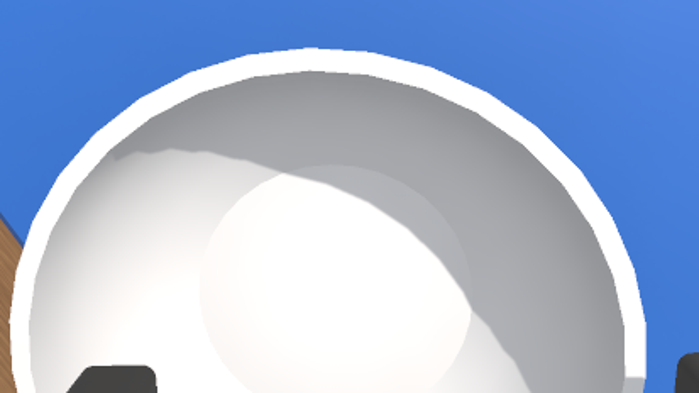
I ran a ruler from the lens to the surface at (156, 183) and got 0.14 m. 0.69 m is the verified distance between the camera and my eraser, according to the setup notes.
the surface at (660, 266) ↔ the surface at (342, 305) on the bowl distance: 0.06 m
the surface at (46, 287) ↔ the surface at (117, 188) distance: 0.02 m
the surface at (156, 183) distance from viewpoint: 0.14 m
